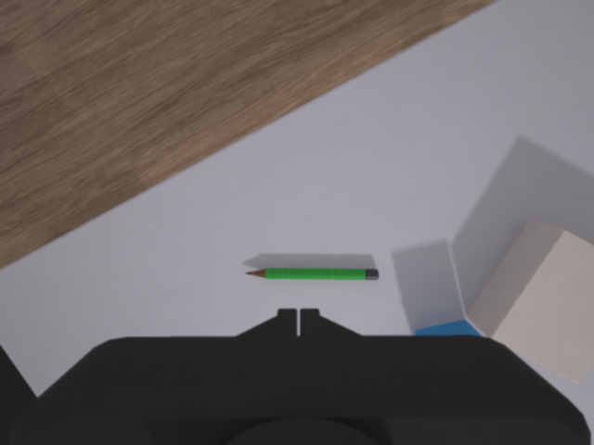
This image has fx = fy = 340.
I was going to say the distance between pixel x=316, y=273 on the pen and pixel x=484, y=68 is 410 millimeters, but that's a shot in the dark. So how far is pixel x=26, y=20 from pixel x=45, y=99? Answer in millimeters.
roughly 240 millimeters
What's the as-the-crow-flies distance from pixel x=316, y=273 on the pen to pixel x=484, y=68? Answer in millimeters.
roughly 201 millimeters
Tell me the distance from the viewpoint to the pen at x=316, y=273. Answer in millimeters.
roughly 277 millimeters
